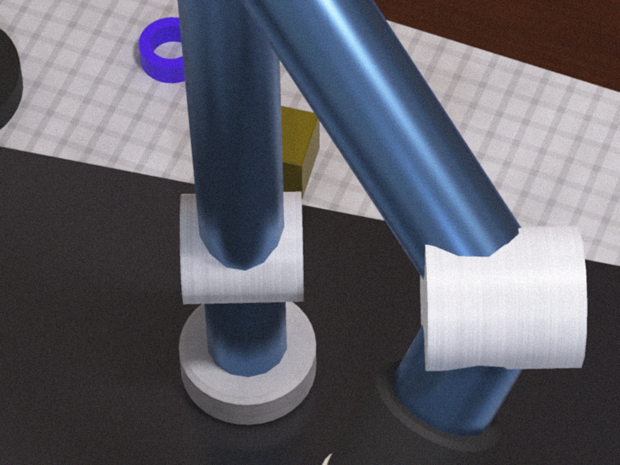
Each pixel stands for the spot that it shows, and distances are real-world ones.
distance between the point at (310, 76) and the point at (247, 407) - 1.7ft.
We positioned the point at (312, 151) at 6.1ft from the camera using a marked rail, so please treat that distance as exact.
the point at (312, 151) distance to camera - 6.1ft.
